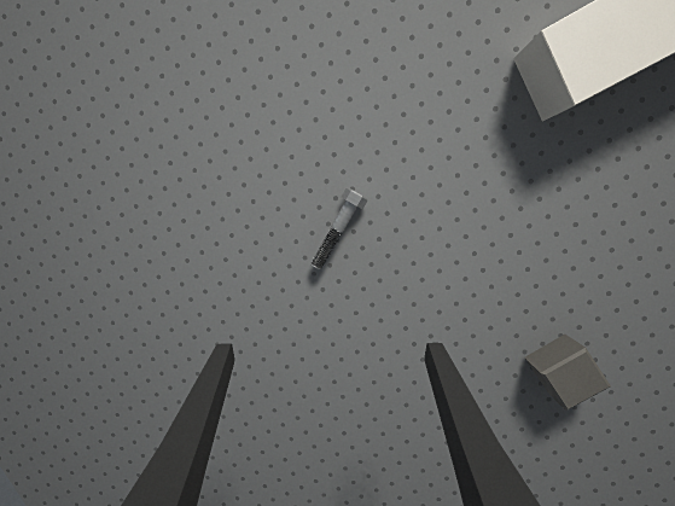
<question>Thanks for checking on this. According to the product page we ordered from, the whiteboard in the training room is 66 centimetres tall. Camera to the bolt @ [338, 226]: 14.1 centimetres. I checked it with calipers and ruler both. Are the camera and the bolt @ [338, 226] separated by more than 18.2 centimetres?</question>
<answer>no</answer>
